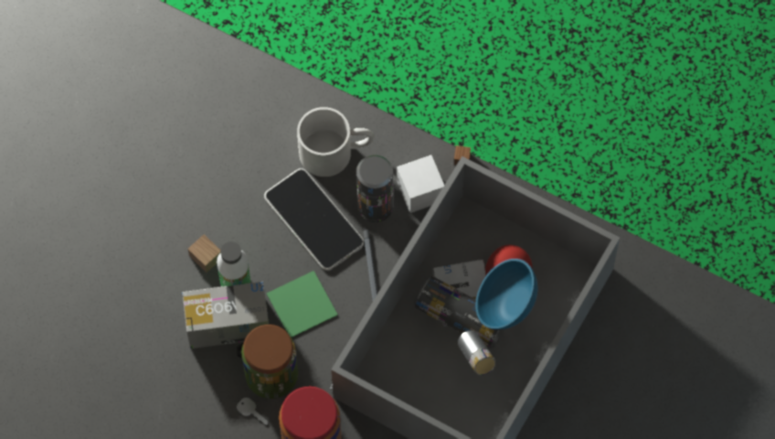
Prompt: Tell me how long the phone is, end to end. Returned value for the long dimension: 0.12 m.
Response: The answer is 0.12 m.

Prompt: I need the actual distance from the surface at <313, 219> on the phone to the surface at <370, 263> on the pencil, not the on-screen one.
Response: It comes to 0.08 m.

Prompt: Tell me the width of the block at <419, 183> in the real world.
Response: 0.05 m

